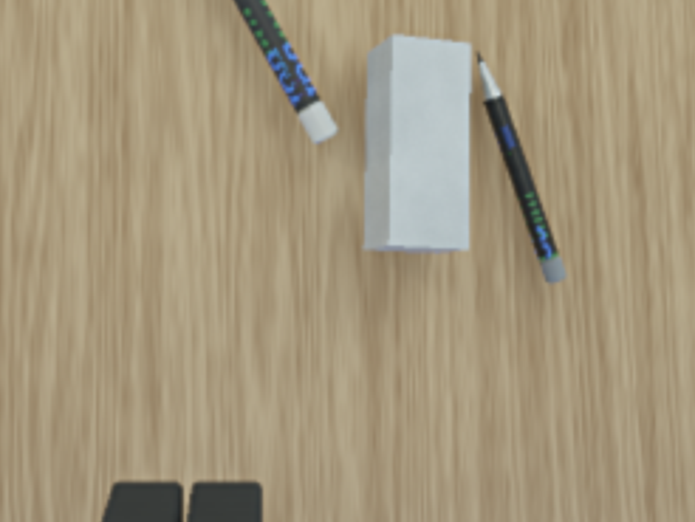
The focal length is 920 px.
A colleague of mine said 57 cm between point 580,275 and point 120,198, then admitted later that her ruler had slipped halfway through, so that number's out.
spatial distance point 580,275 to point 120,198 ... 20 cm
